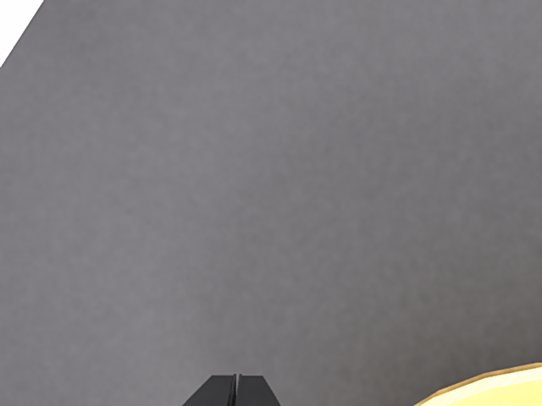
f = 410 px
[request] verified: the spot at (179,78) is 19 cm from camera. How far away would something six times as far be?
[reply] 114 cm
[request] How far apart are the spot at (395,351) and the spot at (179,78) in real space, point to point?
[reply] 15.4 cm
